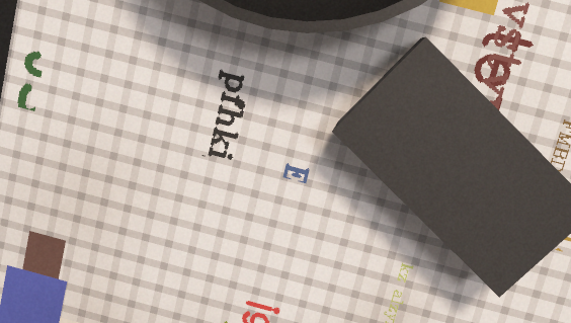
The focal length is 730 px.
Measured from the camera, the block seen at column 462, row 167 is 20.4 centimeters away.
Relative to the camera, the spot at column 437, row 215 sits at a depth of 20.7 centimeters.
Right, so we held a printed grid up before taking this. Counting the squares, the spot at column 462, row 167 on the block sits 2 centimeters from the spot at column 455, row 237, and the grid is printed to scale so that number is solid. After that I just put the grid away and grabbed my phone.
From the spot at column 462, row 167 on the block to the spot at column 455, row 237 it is 2 centimeters.
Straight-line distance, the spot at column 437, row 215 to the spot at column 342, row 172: 4.1 centimeters.
